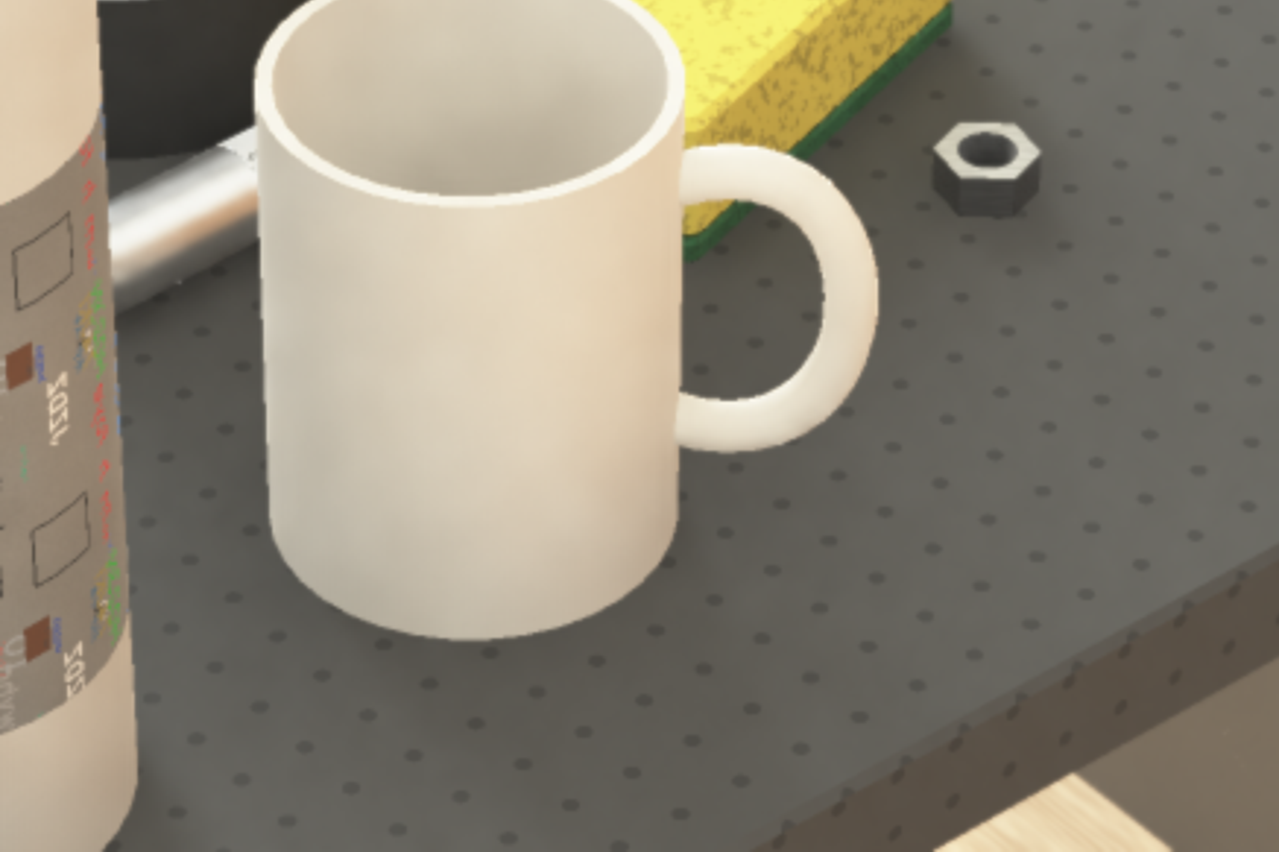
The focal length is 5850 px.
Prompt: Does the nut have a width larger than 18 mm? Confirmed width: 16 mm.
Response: No

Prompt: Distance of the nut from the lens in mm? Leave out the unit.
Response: 923

